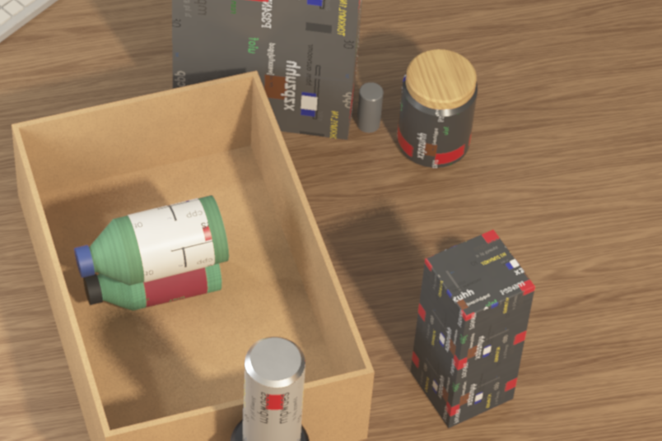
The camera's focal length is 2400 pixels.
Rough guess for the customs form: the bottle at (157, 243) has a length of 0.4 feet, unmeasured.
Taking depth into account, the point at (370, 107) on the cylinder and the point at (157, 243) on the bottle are 1.1 feet apart.
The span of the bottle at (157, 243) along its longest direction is 0.5 feet.
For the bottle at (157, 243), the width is 0.2 feet.
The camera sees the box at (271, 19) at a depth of 8 feet.
